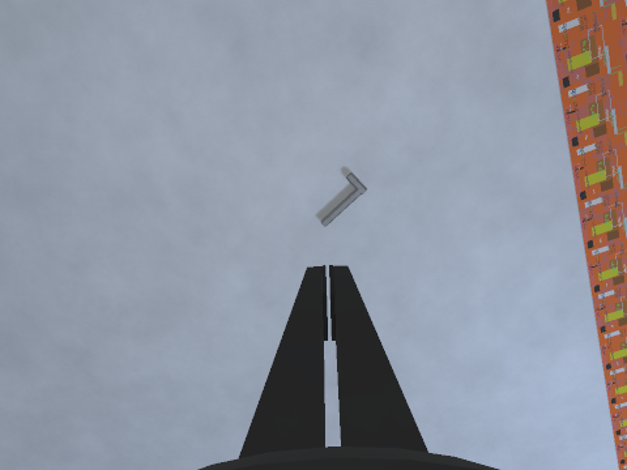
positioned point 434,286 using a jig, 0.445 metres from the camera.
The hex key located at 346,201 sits 0.403 metres from the camera.
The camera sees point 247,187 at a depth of 0.409 metres.
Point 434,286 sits 0.445 metres from the camera.
